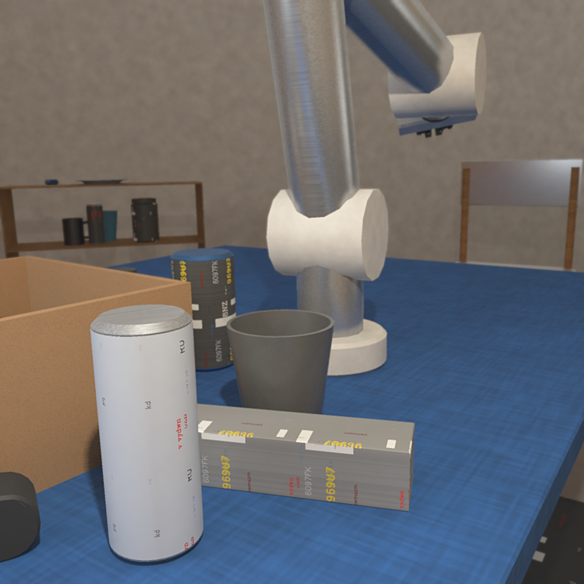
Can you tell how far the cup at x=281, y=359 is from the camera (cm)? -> 43.9
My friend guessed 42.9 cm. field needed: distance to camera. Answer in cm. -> 43.9
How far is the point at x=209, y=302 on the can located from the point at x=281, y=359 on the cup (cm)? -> 19.8
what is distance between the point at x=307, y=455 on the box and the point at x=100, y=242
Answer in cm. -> 178.5
